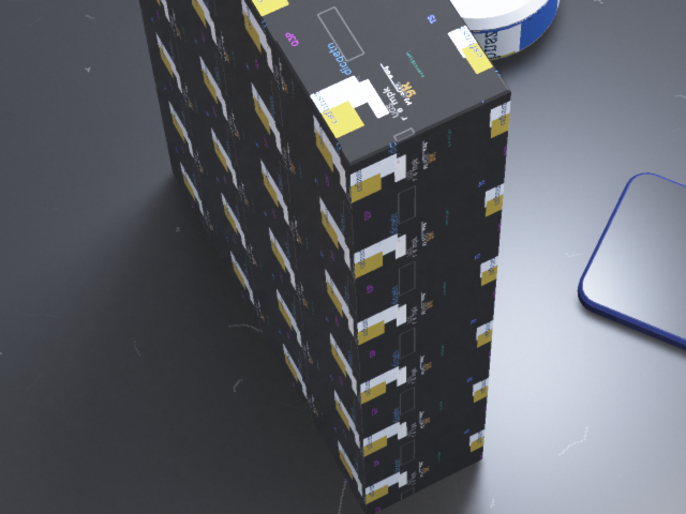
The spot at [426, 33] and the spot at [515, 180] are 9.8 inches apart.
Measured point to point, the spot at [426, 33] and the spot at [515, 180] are 9.8 inches apart.
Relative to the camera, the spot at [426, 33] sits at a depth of 20.3 inches.
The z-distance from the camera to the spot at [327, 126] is 19.9 inches.
